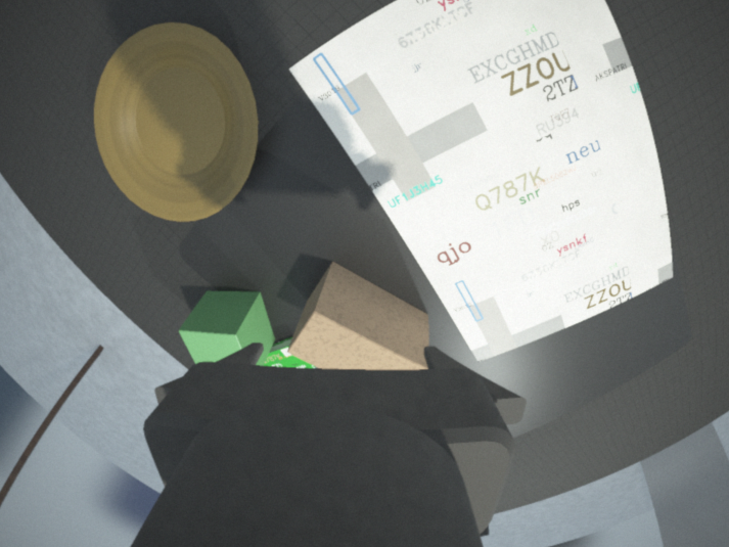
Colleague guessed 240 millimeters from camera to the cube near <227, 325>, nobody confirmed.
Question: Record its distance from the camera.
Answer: 276 millimeters.

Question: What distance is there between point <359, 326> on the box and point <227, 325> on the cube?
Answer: They're about 112 millimeters apart.

